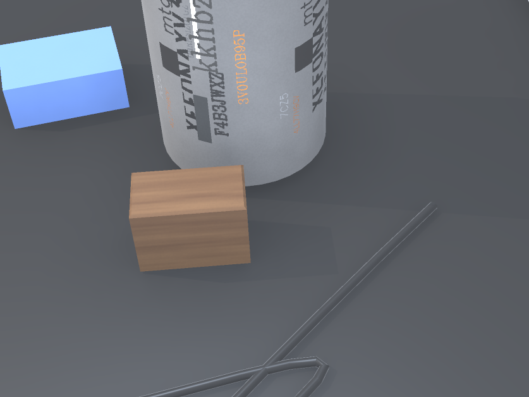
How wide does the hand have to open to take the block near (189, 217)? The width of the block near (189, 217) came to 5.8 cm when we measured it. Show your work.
True size: about 5.8 cm, as given
So the width is 5.8 cm.
